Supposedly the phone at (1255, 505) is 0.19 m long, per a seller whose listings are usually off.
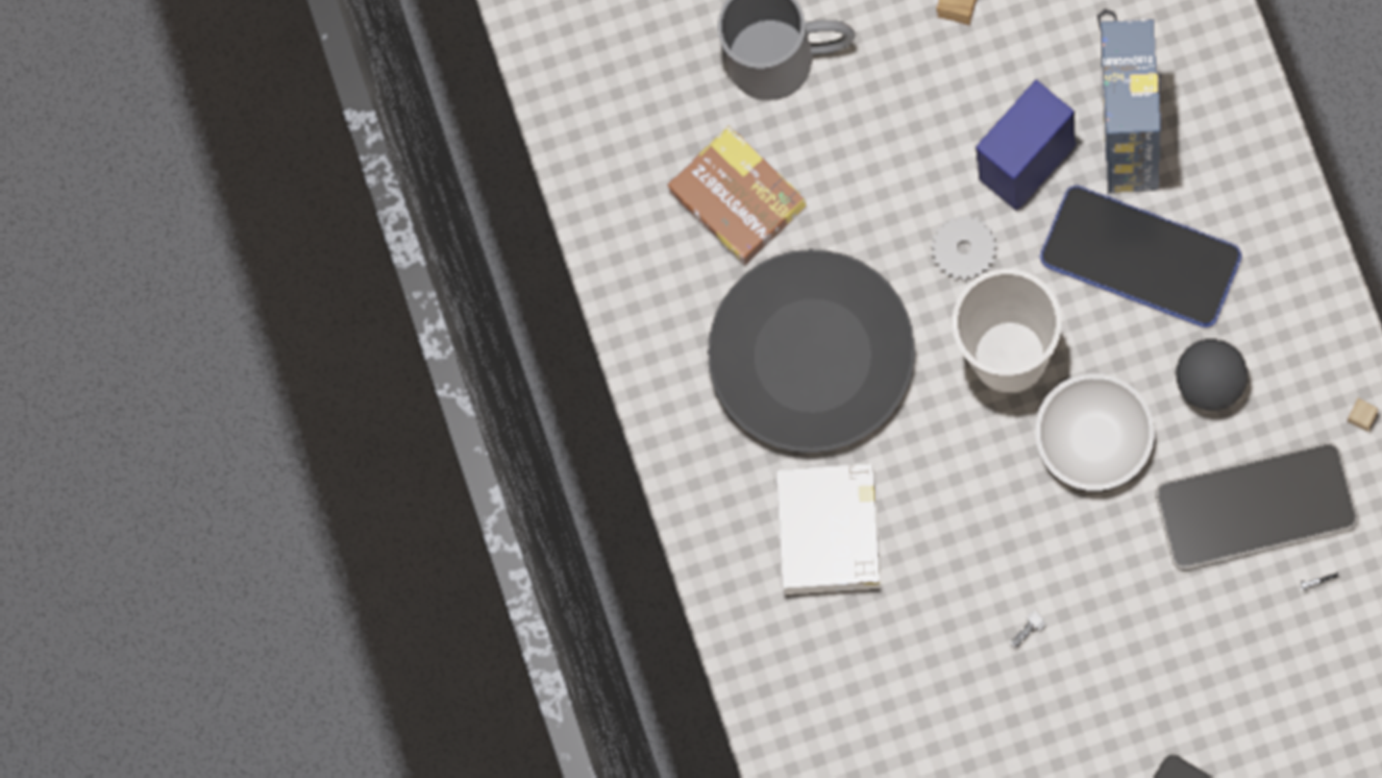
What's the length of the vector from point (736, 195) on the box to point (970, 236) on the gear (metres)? 0.19 m
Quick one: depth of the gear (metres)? 3.68 m
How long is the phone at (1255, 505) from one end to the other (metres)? 0.14 m
